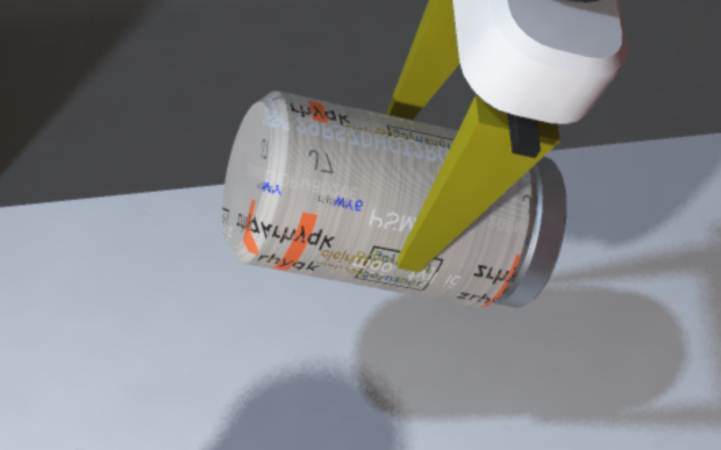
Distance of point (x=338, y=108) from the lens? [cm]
82.6 cm
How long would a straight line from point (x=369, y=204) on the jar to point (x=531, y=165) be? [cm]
8.4 cm
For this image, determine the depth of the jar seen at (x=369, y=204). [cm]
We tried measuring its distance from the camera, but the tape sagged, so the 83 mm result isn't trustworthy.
80.7 cm
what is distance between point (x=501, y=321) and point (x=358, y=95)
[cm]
111.1 cm
